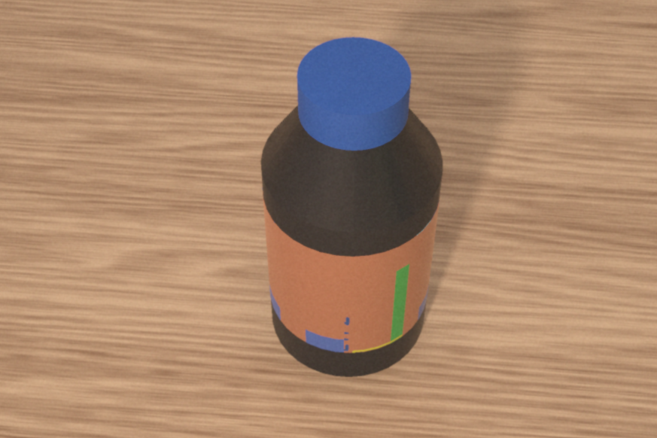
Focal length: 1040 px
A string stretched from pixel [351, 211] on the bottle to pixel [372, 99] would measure 32 mm.
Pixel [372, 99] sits 266 mm from the camera.
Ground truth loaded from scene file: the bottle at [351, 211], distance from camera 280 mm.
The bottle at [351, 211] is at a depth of 280 mm.
